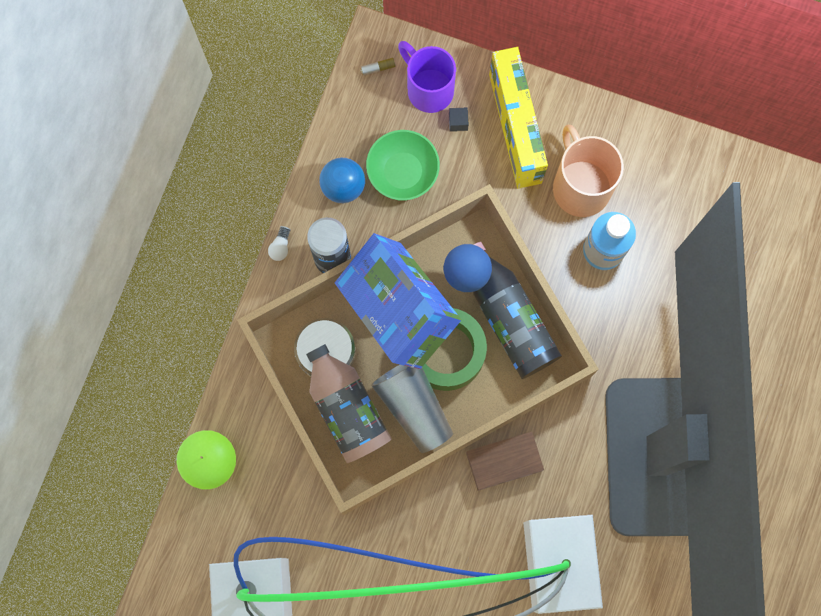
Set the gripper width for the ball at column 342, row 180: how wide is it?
0.06 m.

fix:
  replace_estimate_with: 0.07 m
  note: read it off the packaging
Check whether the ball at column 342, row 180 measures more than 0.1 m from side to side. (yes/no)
No.

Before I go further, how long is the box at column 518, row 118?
0.22 m.

